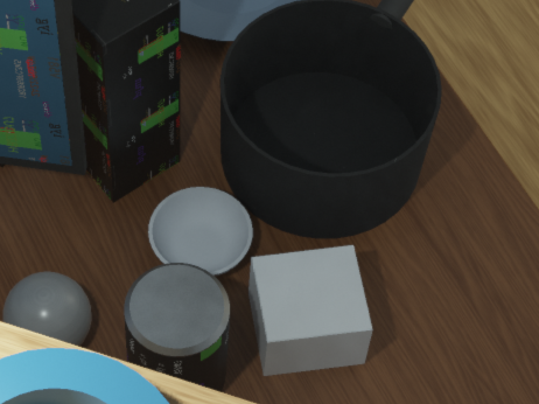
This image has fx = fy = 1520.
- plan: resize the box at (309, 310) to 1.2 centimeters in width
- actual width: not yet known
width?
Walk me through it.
Depth ≈ 112.1 cm
Opposite edges: (253, 317), (366, 303)
Span in the image = √((366 - 253)² + (317 - 303)²) = 114 px
Real span = depth × span in the image / focal length = 112.1 × 114 / 1520 = 8.4 cm
